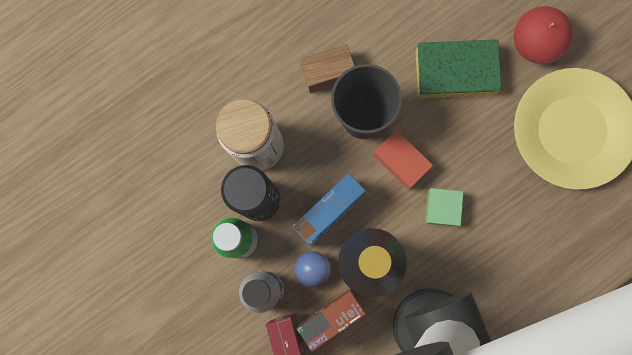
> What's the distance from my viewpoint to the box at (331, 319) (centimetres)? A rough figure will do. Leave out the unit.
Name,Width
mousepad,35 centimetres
80
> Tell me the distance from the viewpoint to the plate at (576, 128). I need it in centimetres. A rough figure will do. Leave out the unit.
90
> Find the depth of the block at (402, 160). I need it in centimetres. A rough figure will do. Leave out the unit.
88
